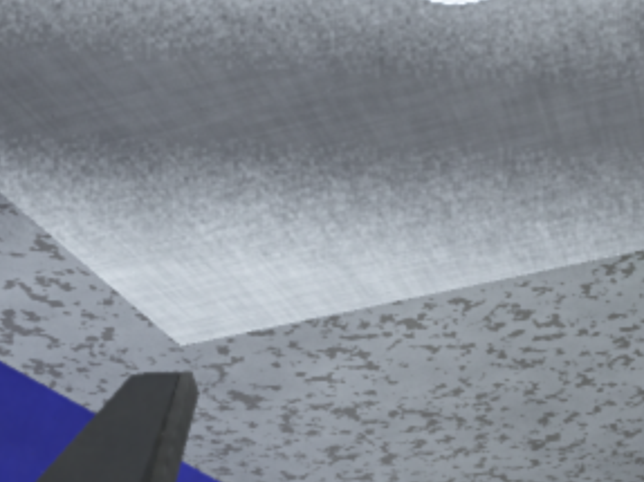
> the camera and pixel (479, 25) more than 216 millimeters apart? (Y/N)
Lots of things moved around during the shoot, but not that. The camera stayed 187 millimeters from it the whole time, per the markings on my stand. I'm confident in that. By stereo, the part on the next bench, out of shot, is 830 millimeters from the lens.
N.
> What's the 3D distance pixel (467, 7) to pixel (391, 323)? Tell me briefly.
Straight line: 143 millimeters.
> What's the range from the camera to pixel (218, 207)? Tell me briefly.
The depth is 246 millimeters.
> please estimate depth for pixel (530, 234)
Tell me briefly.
253 millimeters from the camera.
